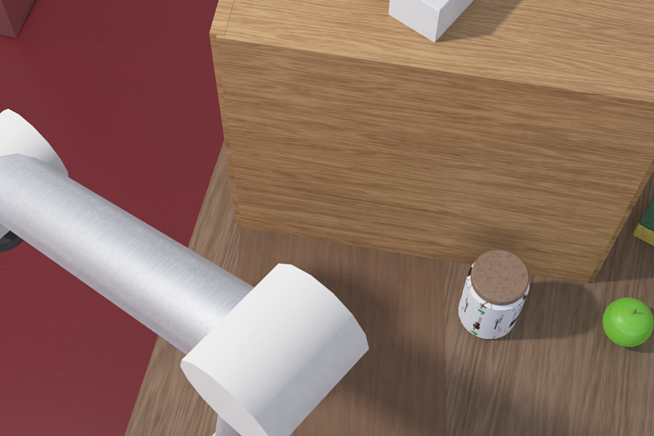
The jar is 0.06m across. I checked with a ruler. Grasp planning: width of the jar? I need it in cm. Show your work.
True span = 6.0 cm (from the question)
Answer: 6.0 cm
